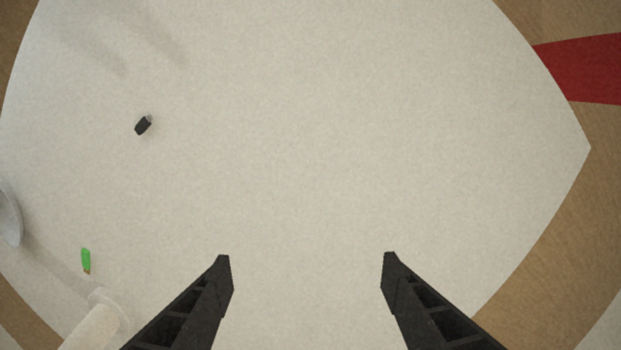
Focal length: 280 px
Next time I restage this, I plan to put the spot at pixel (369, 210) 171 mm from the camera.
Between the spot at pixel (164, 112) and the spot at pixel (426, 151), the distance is 290 mm.
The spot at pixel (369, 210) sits 298 mm from the camera.
